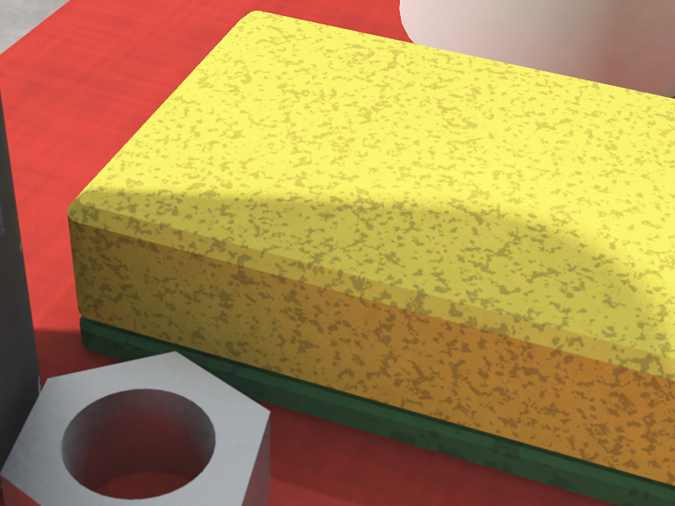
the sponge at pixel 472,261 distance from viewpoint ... 7.8 in
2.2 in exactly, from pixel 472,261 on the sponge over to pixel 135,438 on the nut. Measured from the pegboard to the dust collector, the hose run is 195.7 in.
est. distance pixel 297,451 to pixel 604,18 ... 4.8 in
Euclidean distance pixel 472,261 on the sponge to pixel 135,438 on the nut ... 2.2 in
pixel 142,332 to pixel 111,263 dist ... 0.5 in
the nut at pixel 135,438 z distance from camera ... 7.9 in
